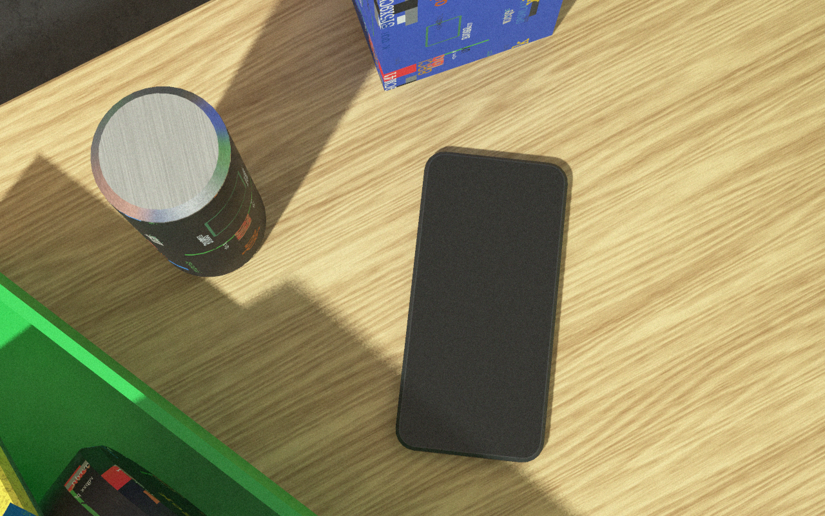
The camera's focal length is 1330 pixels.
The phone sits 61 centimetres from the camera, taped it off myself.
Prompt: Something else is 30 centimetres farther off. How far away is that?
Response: 91 centimetres

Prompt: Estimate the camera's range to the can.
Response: around 49.2 centimetres

